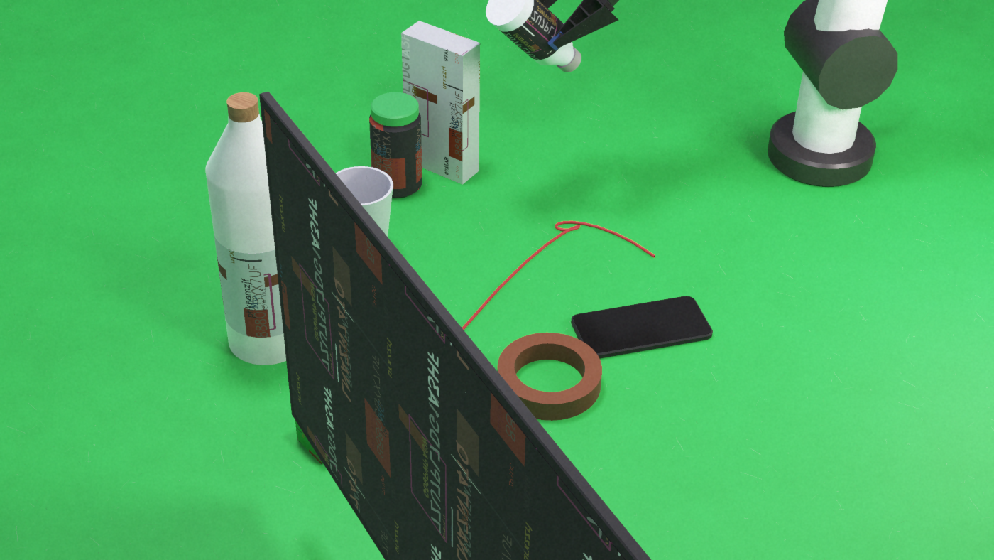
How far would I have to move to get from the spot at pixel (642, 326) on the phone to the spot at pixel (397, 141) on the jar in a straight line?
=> Approximately 0.38 meters.
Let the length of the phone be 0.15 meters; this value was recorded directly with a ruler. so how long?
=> 0.15 meters.
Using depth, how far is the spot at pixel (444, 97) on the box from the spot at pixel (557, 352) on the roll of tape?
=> Approximately 0.39 meters.
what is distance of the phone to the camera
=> Approximately 1.67 meters.
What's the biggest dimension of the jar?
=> Approximately 0.13 meters.
